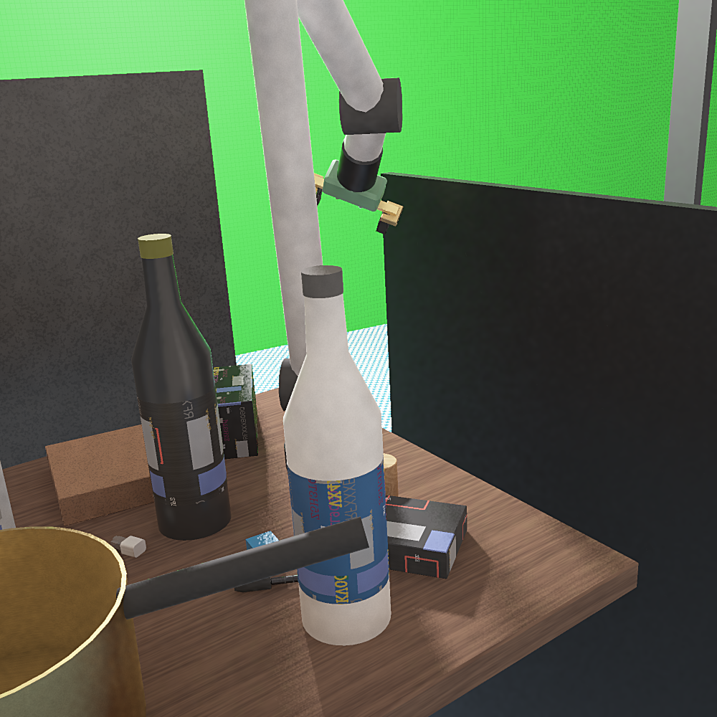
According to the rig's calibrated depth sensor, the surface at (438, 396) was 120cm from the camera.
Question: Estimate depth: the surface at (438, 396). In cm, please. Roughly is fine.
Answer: 120cm, as you mentioned.

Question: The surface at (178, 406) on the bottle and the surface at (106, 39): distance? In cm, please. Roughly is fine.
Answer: 291cm

